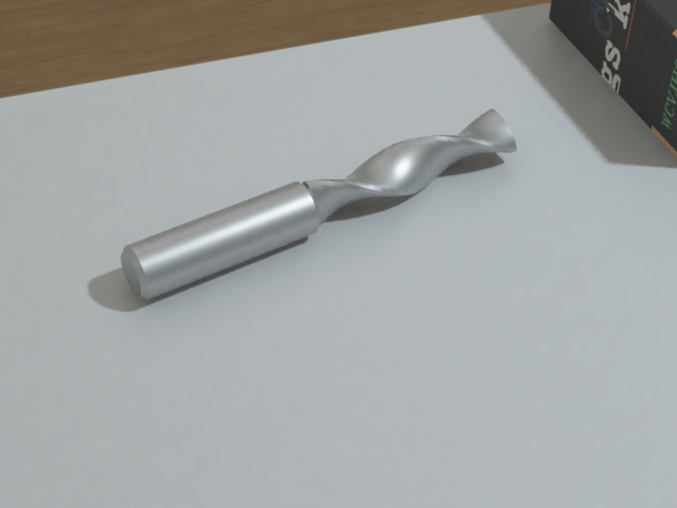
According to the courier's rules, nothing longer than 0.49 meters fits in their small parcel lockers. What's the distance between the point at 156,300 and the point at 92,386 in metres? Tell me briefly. Straight-line distance, the point at 156,300 to the point at 92,386: 0.027 meters.
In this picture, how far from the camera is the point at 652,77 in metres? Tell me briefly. The range from the camera to the point at 652,77 is 0.343 meters.
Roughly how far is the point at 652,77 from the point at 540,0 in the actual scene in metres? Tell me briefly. Going straight from the point at 652,77 to the point at 540,0 covers 1.667 meters.
